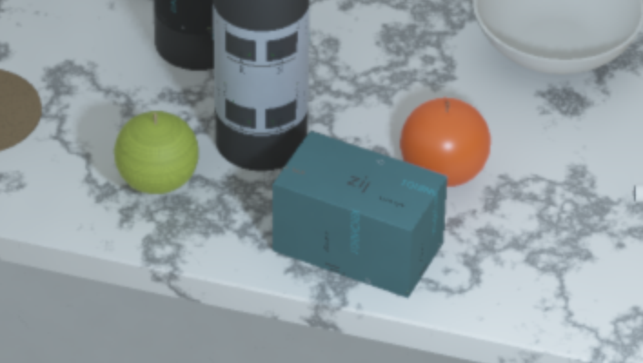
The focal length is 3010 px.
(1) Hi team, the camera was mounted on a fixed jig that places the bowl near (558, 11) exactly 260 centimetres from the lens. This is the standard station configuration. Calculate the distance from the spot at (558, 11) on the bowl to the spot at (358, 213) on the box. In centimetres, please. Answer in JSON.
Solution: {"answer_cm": 38}
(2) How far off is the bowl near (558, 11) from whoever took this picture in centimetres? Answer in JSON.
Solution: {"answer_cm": 260}
